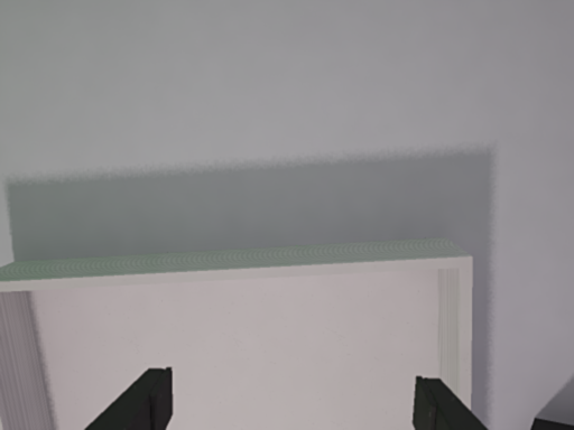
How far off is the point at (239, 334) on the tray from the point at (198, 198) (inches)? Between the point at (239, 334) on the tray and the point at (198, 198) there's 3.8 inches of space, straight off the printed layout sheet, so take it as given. 3.8 inches
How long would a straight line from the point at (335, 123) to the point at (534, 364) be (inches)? ~8.3 inches
